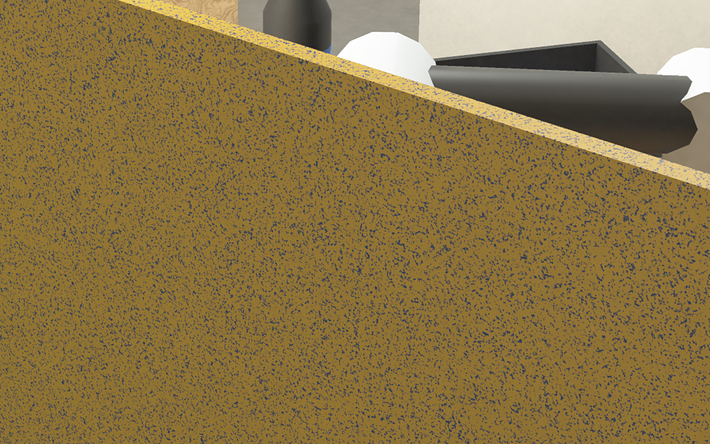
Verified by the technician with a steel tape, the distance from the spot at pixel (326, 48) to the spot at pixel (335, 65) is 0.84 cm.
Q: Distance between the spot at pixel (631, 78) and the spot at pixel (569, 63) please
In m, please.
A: approx. 0.5m
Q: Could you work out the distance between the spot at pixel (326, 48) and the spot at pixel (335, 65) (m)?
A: About 0.84m, going by the photo. Is 0.84 cm a typo?
